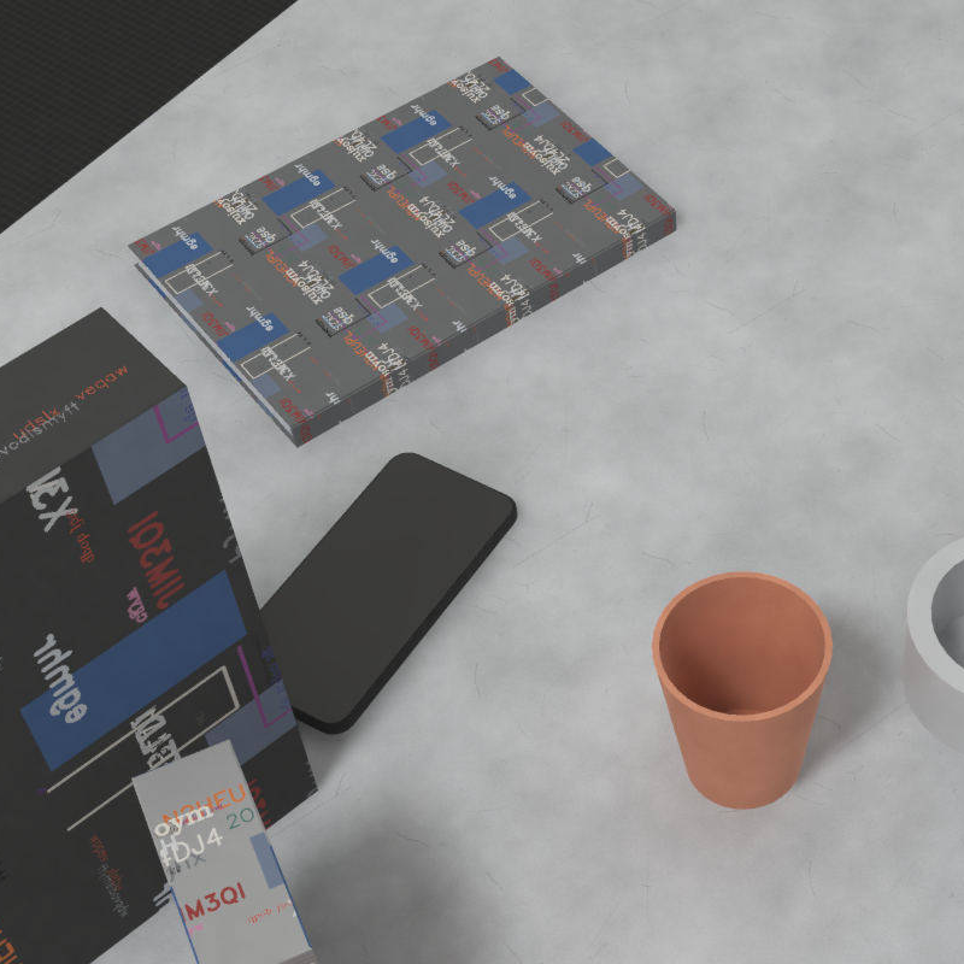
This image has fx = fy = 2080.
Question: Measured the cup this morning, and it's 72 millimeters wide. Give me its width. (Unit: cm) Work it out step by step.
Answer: True size = 7.2 cm (as stated)
So the width is 7.2 cm.
